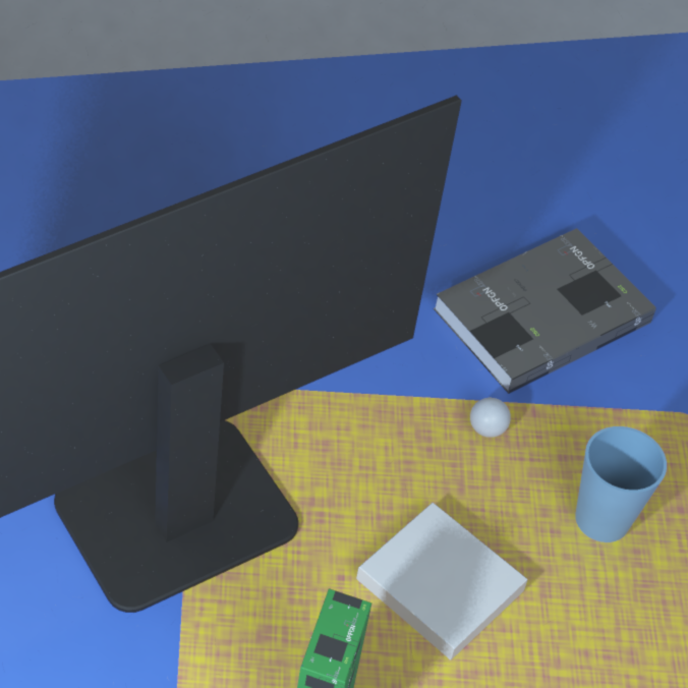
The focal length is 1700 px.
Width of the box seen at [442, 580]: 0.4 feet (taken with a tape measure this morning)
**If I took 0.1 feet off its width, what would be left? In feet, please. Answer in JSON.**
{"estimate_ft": 0.3}

